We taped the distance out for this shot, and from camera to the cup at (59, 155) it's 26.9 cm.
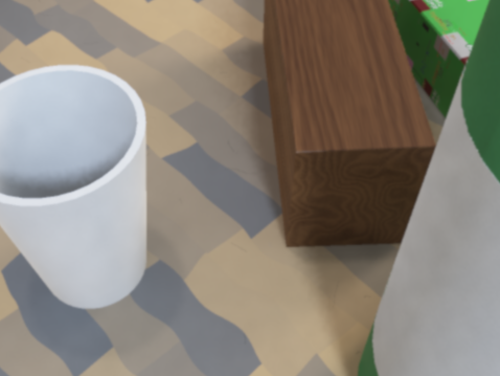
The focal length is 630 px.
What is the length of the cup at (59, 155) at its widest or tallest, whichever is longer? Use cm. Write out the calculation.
Depth = 26.9 cm (given)
Edges: (7, 81), (145, 259)
Apparent size = sqrt((145 - 7)^2 + (259 - 81)^2) = 225 px
Real size = depth * apparent size / focal length = 26.9 * 225 / 630 = 9.6 cm
